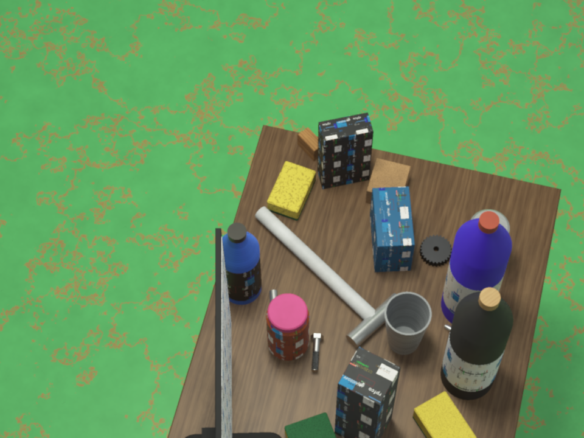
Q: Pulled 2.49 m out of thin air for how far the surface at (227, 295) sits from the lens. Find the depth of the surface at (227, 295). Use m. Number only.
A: 2.09
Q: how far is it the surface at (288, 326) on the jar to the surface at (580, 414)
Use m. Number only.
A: 1.02
